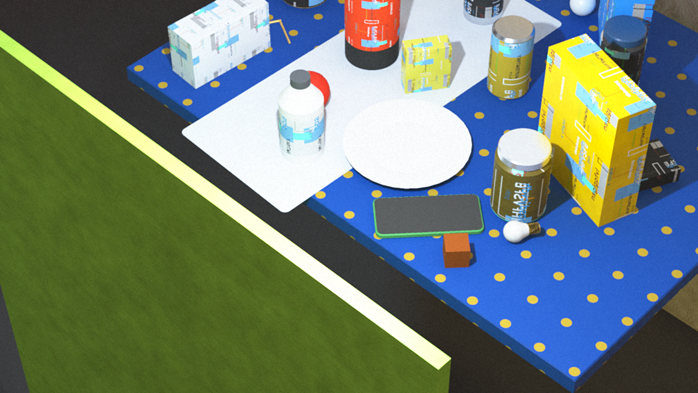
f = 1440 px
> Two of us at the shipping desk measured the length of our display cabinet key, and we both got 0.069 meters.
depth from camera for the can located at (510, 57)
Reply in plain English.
The distance between the lens and the can located at (510, 57) is 2.2 meters.
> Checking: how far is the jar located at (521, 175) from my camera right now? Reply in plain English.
The camera sees the jar located at (521, 175) at a depth of 2 meters.
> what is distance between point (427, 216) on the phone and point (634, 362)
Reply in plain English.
Between point (427, 216) on the phone and point (634, 362), the distance is 0.9 meters.
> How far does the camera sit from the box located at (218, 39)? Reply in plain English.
The distance from the camera to the box located at (218, 39) is 2.2 meters.
